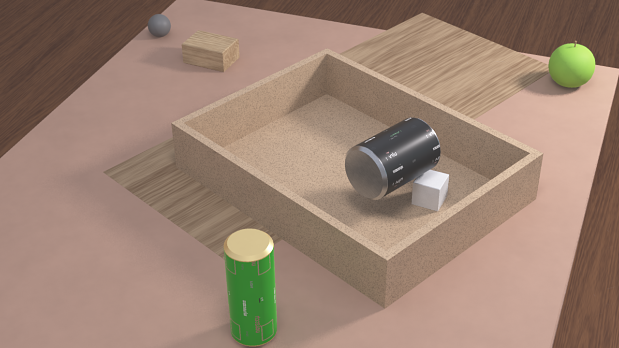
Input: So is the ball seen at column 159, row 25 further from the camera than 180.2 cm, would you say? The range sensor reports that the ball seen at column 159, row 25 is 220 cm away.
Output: yes
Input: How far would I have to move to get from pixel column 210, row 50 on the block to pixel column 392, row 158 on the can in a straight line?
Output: 65.3 cm
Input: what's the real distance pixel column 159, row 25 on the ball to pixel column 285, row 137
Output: 50.8 cm
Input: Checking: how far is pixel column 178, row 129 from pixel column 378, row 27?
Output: 270 cm
